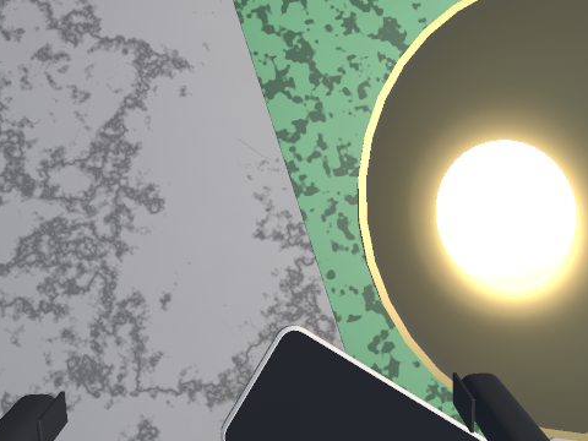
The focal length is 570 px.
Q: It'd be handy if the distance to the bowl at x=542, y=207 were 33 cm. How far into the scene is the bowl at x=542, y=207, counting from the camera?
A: Roughly 29.9 cm from the viewpoint.
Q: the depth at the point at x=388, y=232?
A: It's roughly 26.8 cm from the lens.
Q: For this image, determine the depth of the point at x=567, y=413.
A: Around 23.7 cm.
